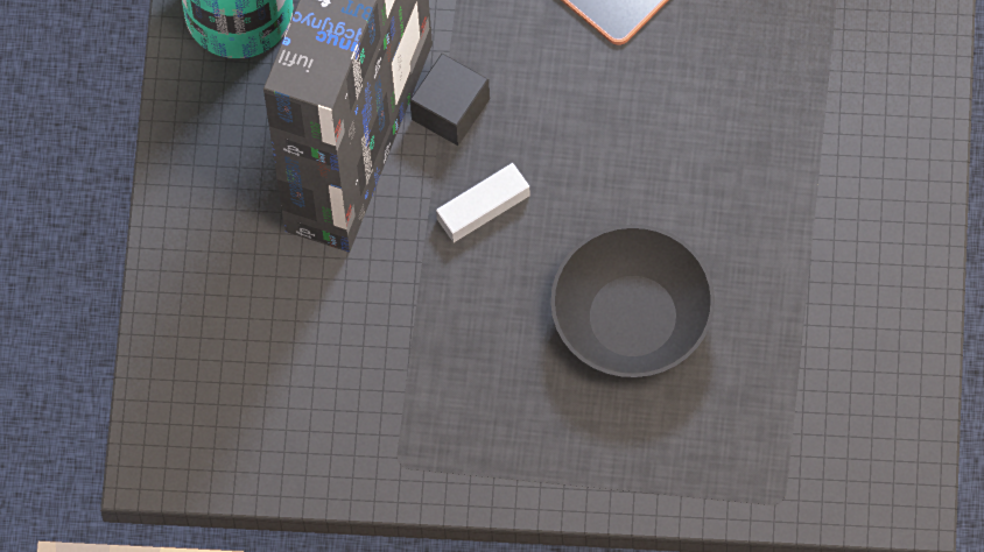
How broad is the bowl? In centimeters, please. 12 cm.
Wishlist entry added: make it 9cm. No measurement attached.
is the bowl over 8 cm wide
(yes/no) Yes.
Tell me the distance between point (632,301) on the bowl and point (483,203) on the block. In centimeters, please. 14 cm.
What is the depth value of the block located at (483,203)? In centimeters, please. 448 cm.
